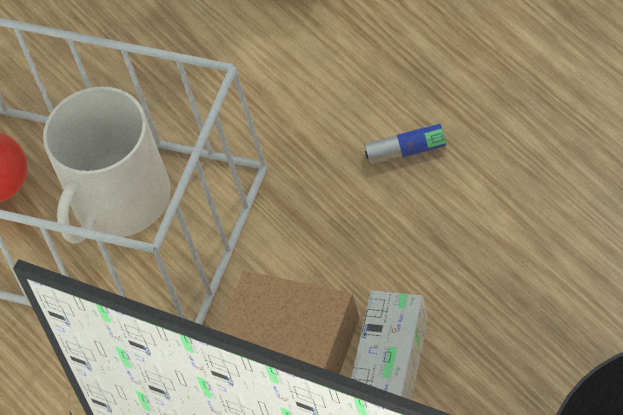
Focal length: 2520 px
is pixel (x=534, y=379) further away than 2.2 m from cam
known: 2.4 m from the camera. yes
